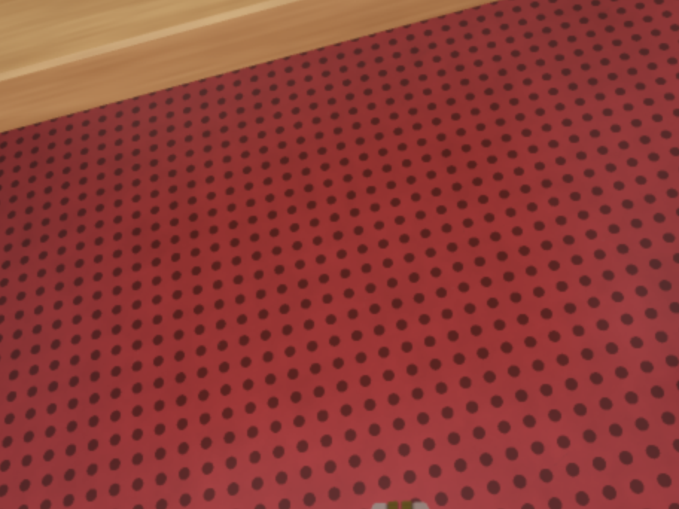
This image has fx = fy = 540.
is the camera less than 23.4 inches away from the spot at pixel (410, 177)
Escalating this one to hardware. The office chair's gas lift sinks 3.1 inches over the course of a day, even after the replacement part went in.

No

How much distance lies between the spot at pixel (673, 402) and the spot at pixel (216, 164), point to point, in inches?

About 32.9 inches

